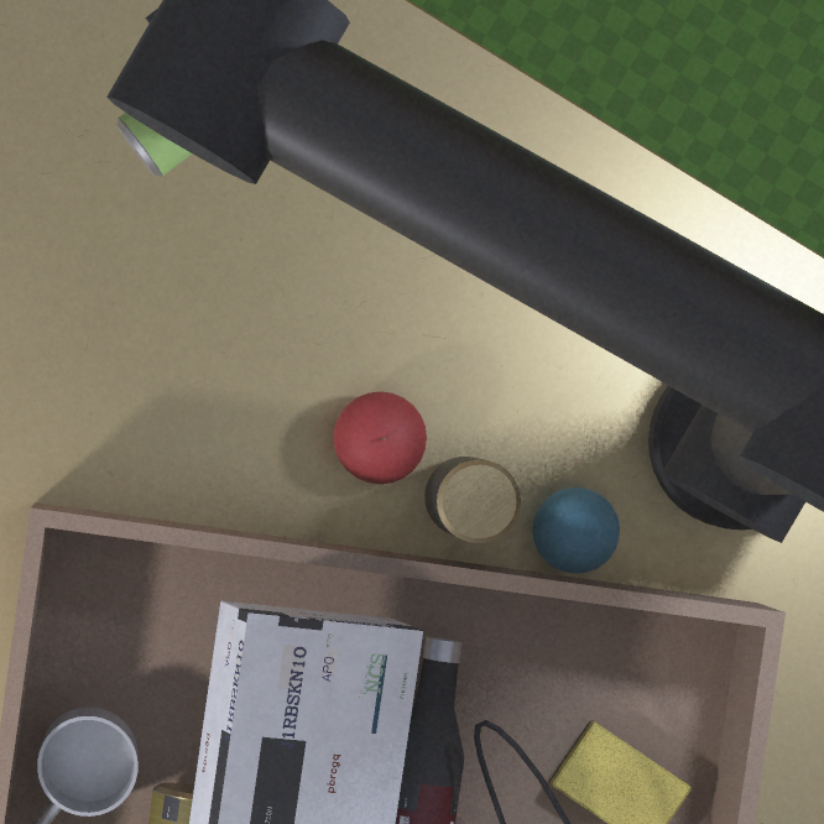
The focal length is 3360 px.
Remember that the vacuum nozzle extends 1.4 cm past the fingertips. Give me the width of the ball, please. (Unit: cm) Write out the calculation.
Depth ~ 270.3 cm
Edges: (532, 530), (619, 530)
Size in the image = 619 - 532 = 87 px
Real size = depth * size in the image / focal length = 270.3 * 87 / 3360 = 7.0 cm
